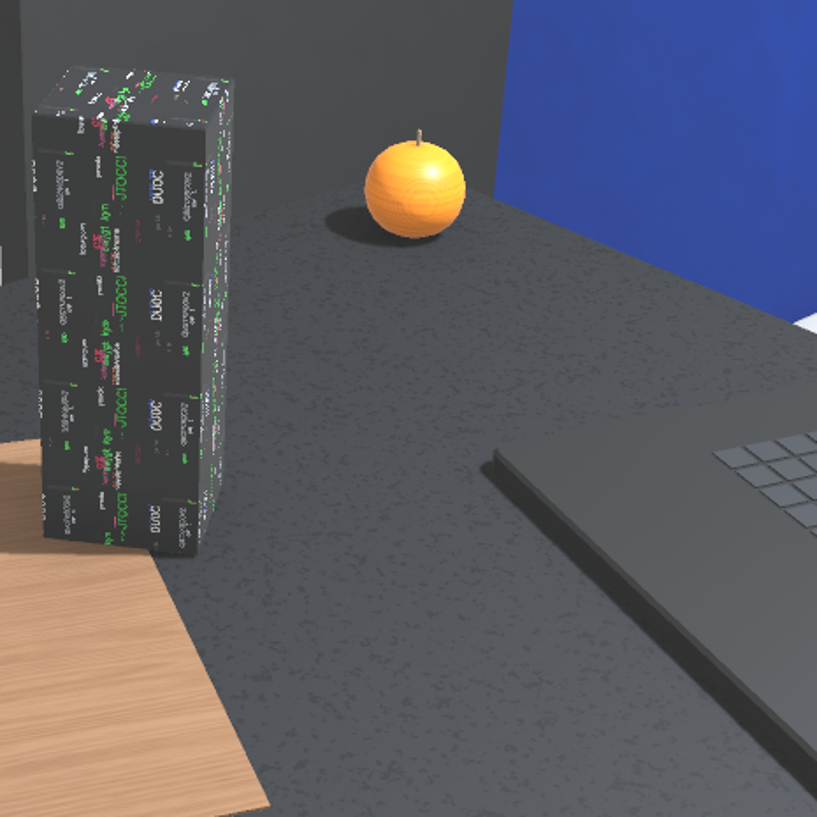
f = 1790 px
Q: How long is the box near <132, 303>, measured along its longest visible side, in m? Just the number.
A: 0.207
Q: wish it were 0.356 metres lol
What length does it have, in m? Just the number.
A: 0.207
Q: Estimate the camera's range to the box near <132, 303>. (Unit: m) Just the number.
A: 0.742
